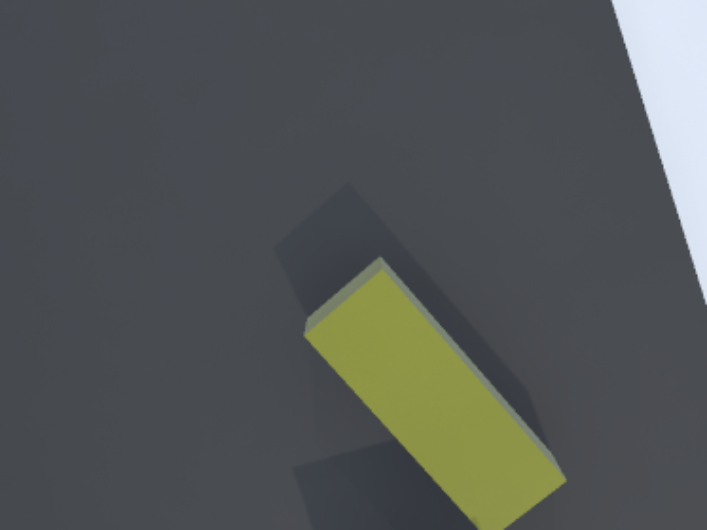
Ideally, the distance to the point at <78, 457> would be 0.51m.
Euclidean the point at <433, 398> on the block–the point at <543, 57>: 0.086m.
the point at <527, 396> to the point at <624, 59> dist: 0.087m.
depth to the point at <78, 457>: 0.257m.
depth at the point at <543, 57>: 0.24m.
